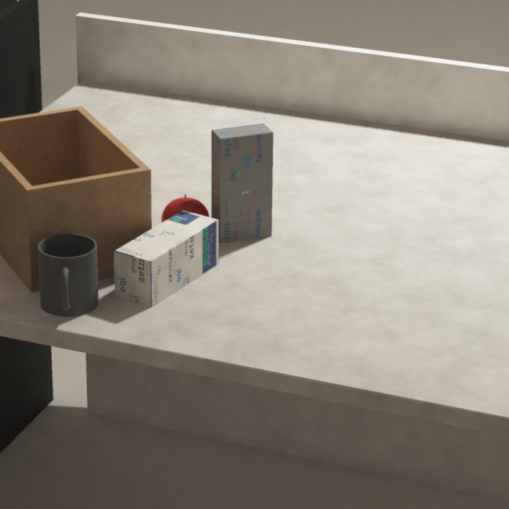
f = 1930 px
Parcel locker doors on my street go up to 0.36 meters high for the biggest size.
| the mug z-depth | 2.86 meters |
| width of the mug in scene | 0.09 meters |
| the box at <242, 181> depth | 3.08 meters |
